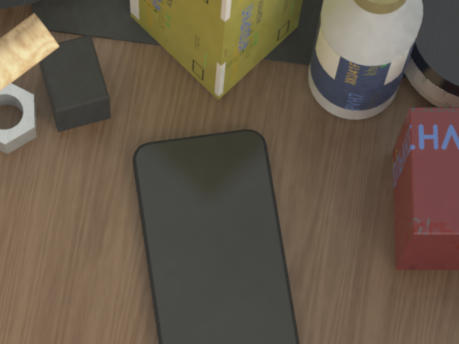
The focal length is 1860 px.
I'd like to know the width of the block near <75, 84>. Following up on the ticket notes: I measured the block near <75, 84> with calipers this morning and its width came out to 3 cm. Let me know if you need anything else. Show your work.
Real size ≈ 3.0 cm (from the question)
So the width is 3.0 cm.
